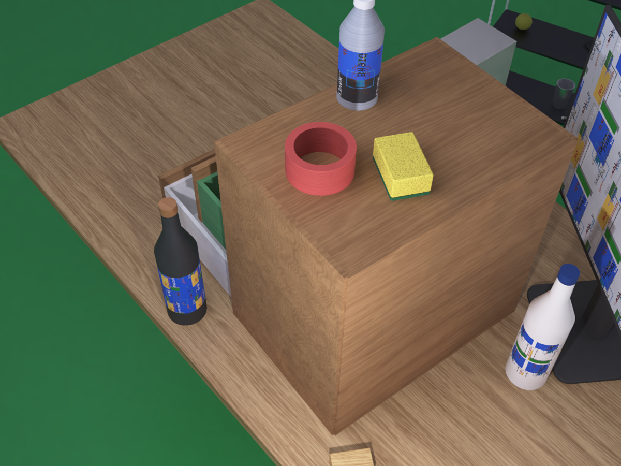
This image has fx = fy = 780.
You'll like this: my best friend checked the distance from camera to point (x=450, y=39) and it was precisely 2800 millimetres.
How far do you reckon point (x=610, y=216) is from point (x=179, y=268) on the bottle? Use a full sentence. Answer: The distance from point (x=179, y=268) on the bottle to point (x=610, y=216) is 755 millimetres.
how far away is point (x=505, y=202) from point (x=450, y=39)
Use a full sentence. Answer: Measured in 3D, the distance from point (x=450, y=39) to point (x=505, y=202) is 1764 millimetres.
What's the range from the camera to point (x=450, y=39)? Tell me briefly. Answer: The range from the camera to point (x=450, y=39) is 2800 millimetres.
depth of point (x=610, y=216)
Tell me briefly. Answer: The z-distance from the camera to point (x=610, y=216) is 1352 millimetres.
